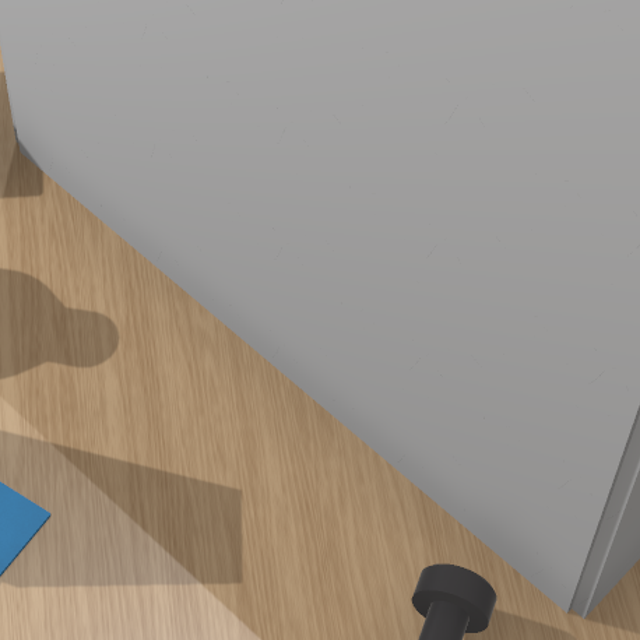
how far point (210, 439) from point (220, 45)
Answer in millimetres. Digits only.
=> 232
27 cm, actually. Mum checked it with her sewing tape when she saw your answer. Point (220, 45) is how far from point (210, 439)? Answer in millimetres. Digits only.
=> 270
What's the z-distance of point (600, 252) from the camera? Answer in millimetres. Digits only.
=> 747
